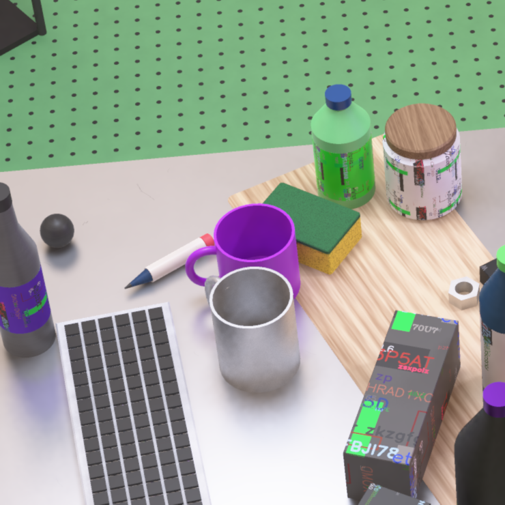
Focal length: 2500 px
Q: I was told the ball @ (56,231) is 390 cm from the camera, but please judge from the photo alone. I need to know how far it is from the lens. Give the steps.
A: Actual size ≈ 3.9 cm
Edge pixels: (39, 230), (74, 230)
Size in the image = 74 − 39 = 35 px
Distance = focal length × actual size ÷ size in the image = 2500 × 3.9 ÷ 35 = 278.6 cm
